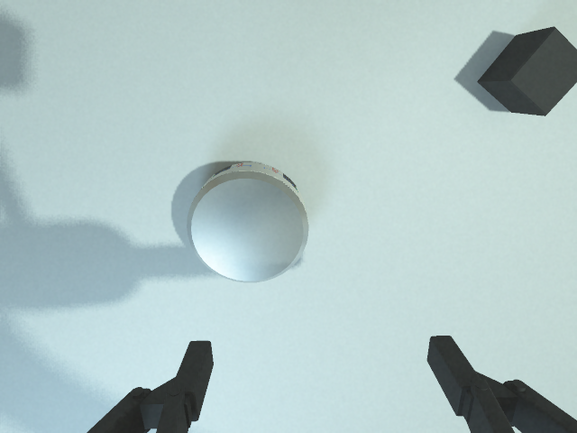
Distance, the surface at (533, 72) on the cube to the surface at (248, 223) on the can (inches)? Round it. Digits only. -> 8
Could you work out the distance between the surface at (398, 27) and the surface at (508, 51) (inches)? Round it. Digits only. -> 3
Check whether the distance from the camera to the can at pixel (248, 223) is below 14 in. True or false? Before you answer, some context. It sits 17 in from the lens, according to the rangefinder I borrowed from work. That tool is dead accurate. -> false
